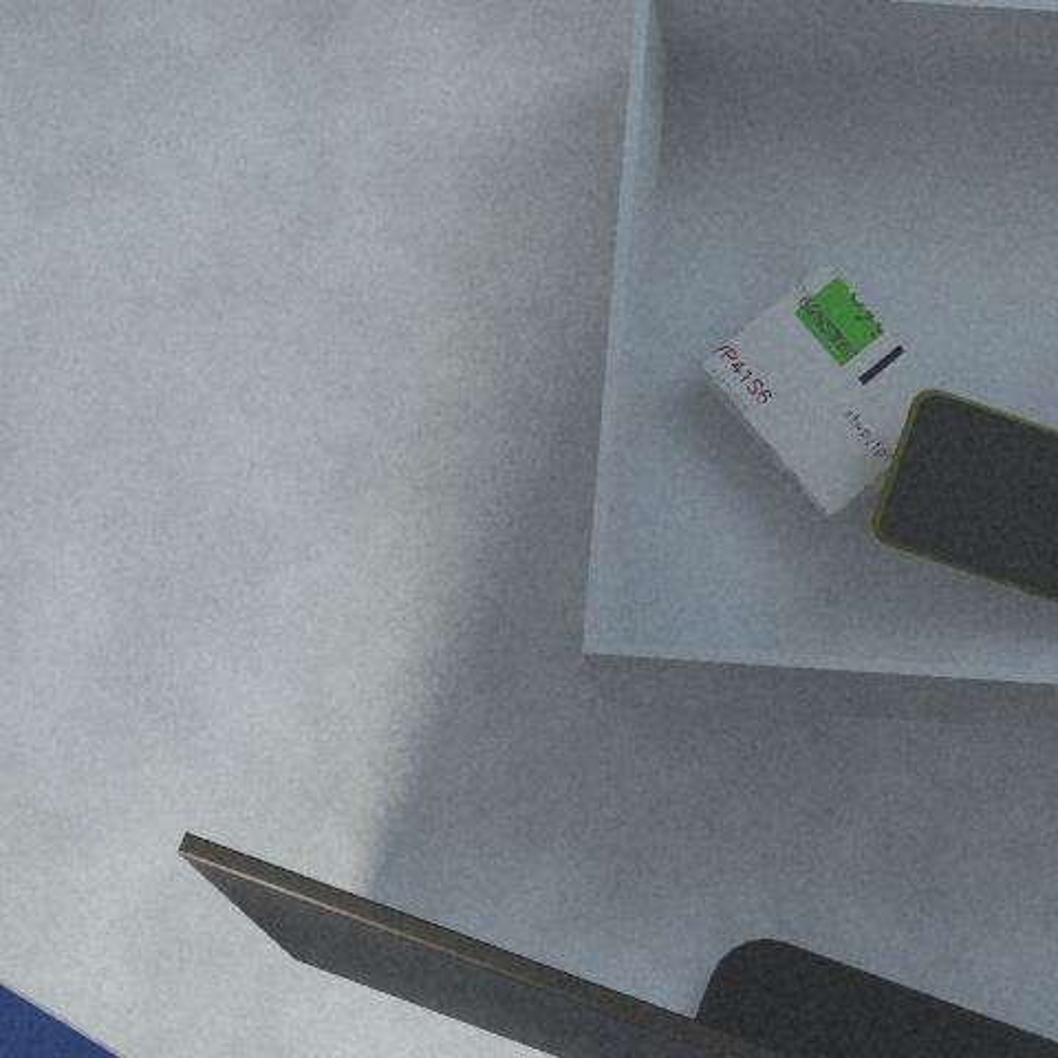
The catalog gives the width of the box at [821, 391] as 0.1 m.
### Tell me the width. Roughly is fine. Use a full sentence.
The width of the box at [821, 391] is 0.1 m.

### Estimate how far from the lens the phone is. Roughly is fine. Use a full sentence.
The distance from the camera to the phone is 2.6 m.

